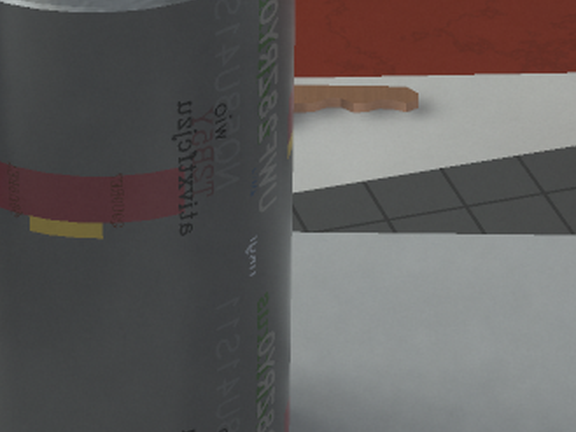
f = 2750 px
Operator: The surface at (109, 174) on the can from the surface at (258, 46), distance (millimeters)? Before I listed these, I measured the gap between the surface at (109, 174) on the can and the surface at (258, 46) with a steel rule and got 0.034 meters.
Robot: 34 millimeters
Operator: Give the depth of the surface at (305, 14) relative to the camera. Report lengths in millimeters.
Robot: Approximately 2182 millimeters
